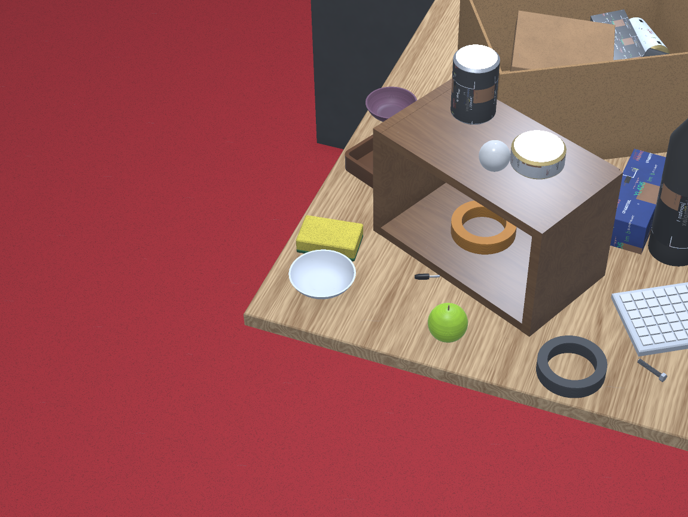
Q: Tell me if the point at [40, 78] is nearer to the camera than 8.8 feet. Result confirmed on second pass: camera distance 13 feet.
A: No
